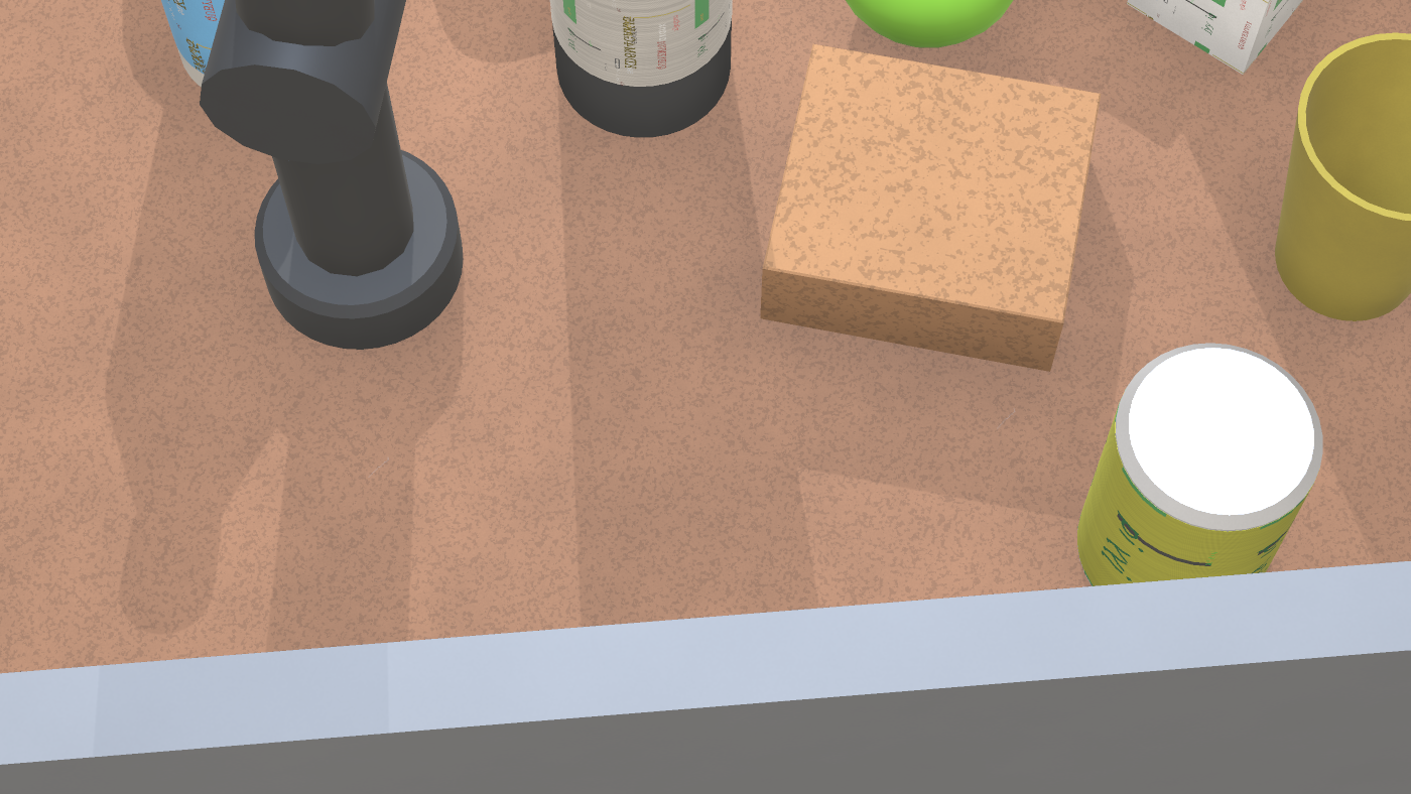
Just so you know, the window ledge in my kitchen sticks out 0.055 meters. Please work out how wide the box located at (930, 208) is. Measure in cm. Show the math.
Distance: about 100.4 cm
Edges: (782, 180), (1078, 233)
Size in pixels = sqrt((1078 - 782)^2 + (233 - 180)^2) = 301 px
Focal length: about 2490 px
Real size = distance * size in pixels / focal length = 100.4 * 301 / 2490 = 12.1 cm
